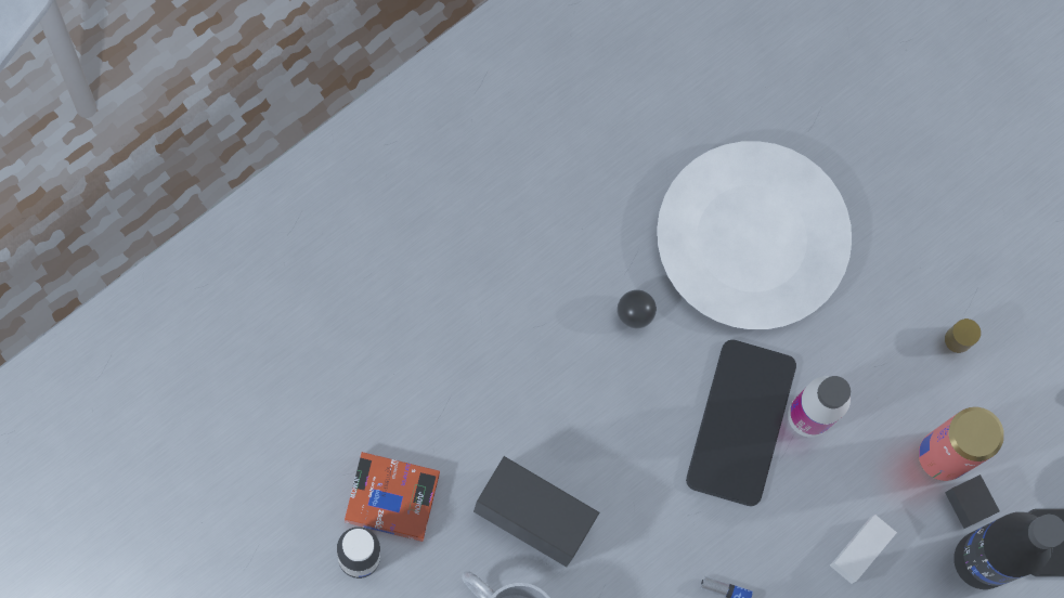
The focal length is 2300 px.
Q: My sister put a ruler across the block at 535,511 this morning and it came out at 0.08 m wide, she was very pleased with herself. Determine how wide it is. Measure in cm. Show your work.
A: Physical size ≈ 8.0 cm (from the question)
So the width is 8.0 cm.
